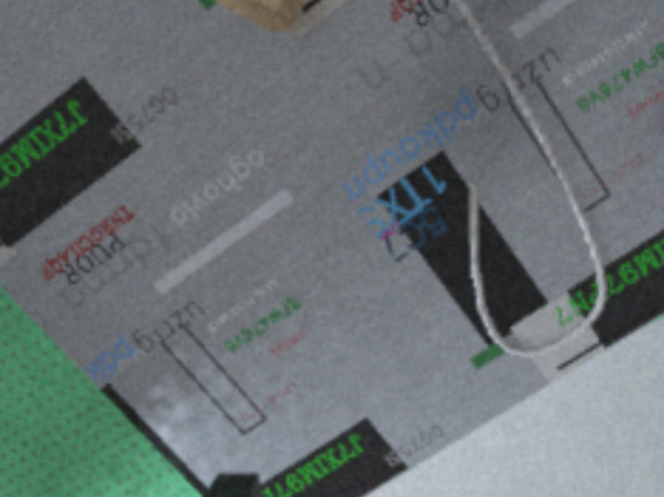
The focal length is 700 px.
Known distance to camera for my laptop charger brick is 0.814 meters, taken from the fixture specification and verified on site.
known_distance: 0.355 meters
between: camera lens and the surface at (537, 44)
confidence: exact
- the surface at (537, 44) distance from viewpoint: 0.355 meters
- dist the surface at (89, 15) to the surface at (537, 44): 0.232 meters
